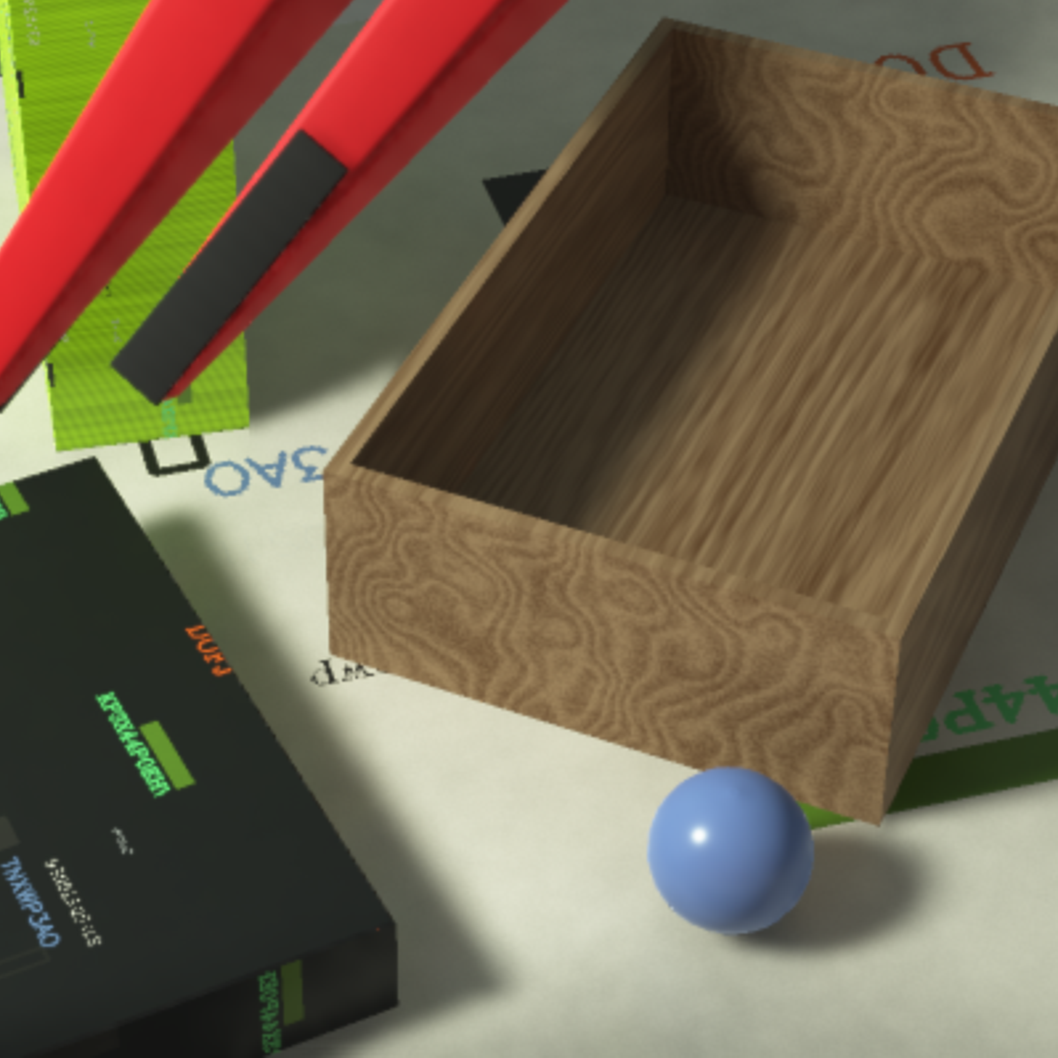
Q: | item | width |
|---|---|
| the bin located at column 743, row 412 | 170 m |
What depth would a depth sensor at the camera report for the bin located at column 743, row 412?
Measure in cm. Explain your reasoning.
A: 170 m can't be right, so I'll go by the picture.
Actual size ≈ 17.0 cm
Endpoints: (452, 300), (1044, 485)
Size in pixels = √((1044 - 452)² + (485 - 300)²) = 620 px
Focal length ≈ 3220 px
Depth = focal length · actual size / size in pixels = 3220 · 17.0 / 620 = 88.3 cm
